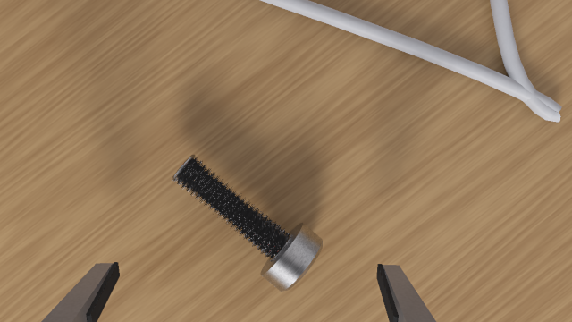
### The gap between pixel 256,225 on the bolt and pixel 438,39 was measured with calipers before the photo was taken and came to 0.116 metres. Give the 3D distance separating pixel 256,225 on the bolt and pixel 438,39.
0.116 metres.

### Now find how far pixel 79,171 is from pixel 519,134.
0.199 metres.

